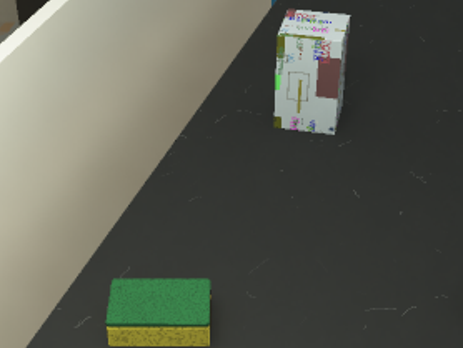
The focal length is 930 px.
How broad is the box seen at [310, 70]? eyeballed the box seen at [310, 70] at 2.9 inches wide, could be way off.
roughly 3.1 inches

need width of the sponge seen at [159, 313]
roughly 2.6 inches

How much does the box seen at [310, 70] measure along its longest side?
roughly 5.6 inches

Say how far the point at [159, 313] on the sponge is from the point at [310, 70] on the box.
roughly 15.7 inches

